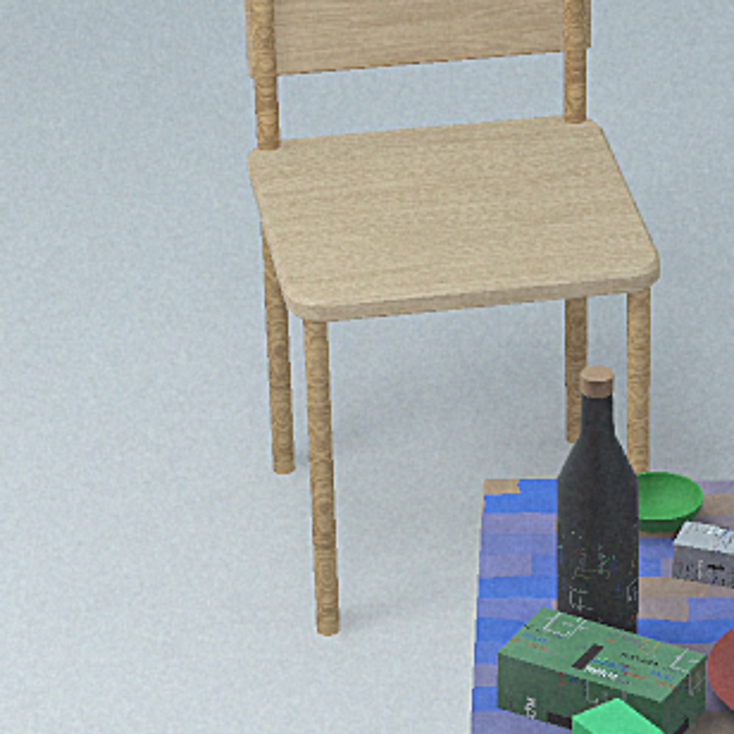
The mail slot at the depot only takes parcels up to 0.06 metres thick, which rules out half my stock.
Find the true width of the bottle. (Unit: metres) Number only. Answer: 0.07
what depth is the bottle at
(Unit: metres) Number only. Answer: 3.96
